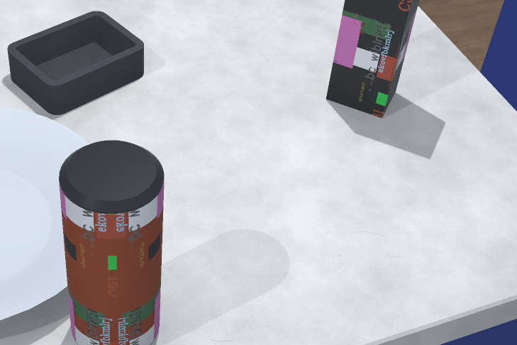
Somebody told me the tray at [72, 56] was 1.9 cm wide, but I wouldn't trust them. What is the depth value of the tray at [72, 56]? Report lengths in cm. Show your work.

Physical span ≈ 10.0 cm
Edges: (17, 86), (137, 38)
Span in pixels = sqrt((137 - 17)^2 + (86 - 38)^2) = 129 px
Focal length ≈ 890 px
Depth = focal length * physical span / span in pixels = 890 * 10.0 / 129 = 69.0 cm
